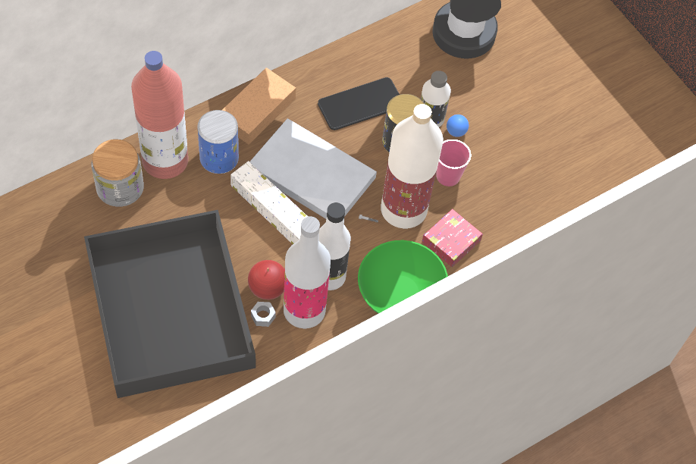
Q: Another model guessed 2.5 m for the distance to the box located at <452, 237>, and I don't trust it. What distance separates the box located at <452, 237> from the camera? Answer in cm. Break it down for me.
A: Real size ≈ 8.8 cm
Edge pixels: (436, 253), (468, 221)
Size in the image = sqrt((468 - 436)^2 + (253 - 221)^2) = 45 px
Focal length ≈ 1300 px
Depth = focal length * real size / size in the image = 1300 * 8.8 / 45 = 254.2 cm
